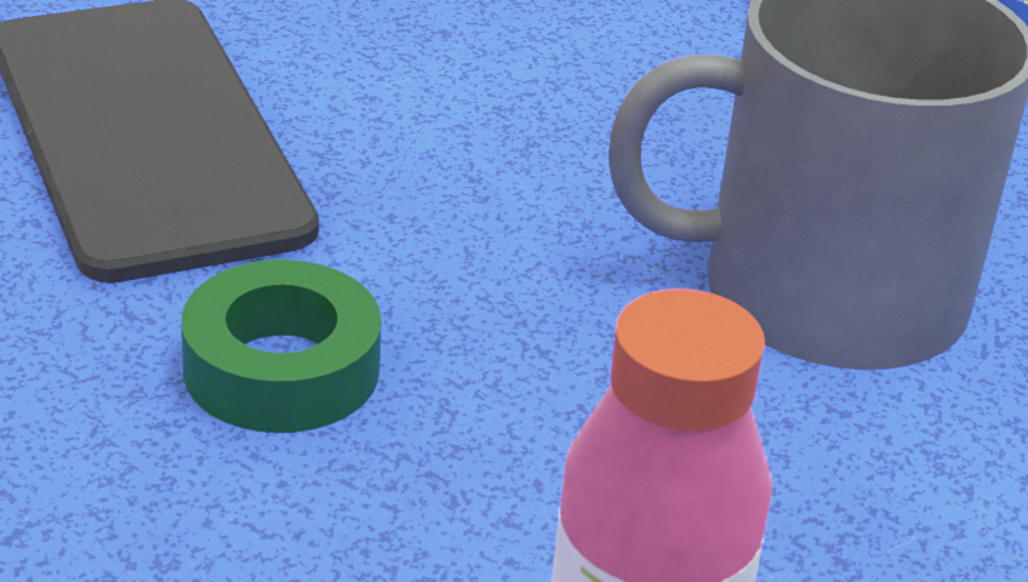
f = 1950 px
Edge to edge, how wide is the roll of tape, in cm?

5.5 cm

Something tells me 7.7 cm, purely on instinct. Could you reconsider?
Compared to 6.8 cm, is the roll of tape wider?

No

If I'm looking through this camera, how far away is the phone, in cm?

64.9 cm

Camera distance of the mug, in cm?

55 cm

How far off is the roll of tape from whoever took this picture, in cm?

53.8 cm

